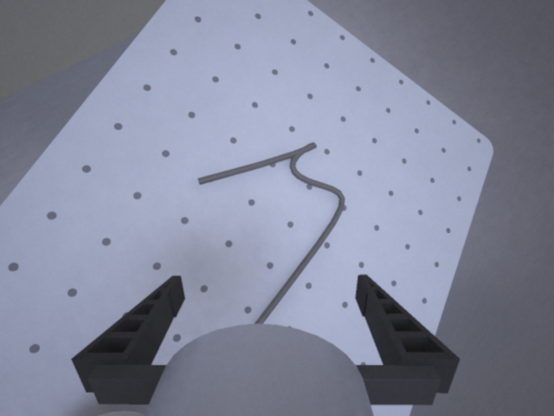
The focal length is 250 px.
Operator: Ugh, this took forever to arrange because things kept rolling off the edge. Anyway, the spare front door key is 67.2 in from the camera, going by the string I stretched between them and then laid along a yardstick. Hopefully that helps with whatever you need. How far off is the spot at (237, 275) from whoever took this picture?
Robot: 9.8 in
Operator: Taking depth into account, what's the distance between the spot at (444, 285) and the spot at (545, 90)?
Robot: 14.9 in
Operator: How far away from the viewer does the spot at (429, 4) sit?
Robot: 14.2 in
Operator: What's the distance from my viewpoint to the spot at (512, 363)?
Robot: 13 in
